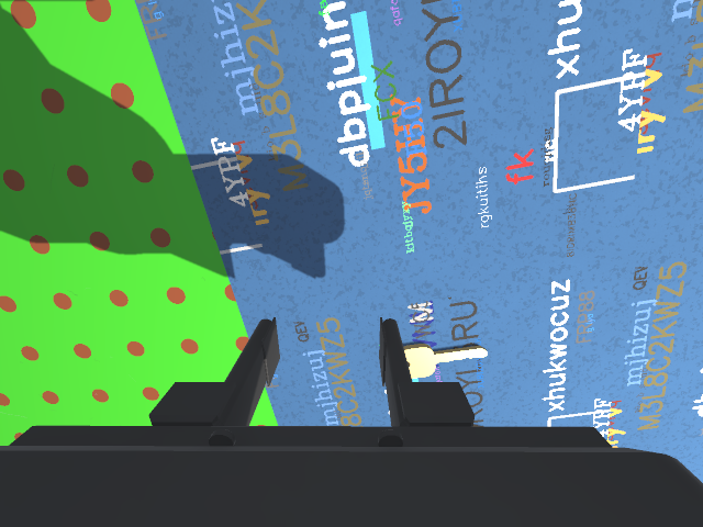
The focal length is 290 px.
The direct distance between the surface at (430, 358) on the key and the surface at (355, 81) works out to 13.8 cm.
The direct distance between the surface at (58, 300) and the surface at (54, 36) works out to 12.3 cm.
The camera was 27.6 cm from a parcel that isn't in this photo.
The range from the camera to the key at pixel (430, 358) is 15.5 cm.
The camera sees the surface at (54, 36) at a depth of 11.6 cm.
